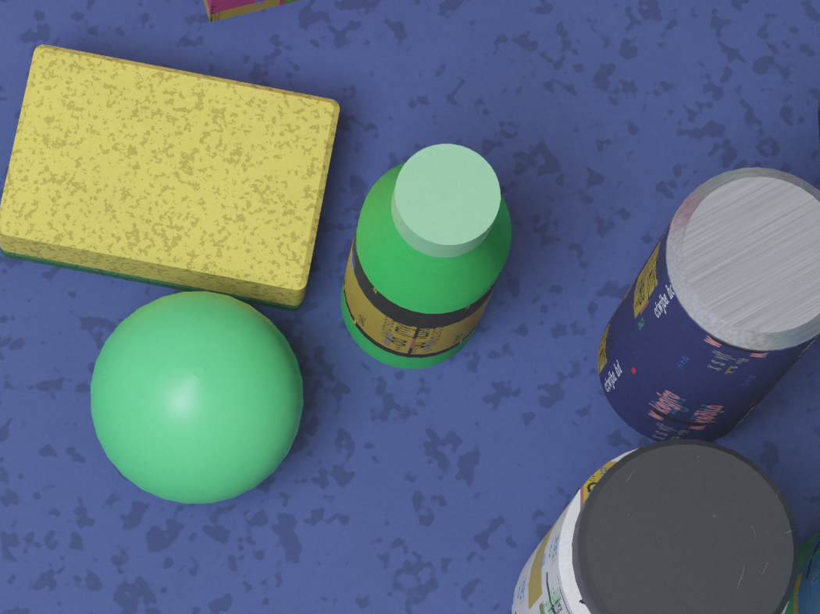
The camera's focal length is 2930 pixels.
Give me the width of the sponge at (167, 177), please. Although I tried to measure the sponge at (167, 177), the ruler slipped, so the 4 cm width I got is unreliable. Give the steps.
Distance from the camera ≈ 92.7 cm
Edge pixels: (145, 283), (186, 72)
Size in pixels = sqrt((186 - 145)^2 + (283 - 72)^2) = 215 px
True size = distance from the camera * size in pixels / focal length = 92.7 * 215 / 2930 = 6.8 cm
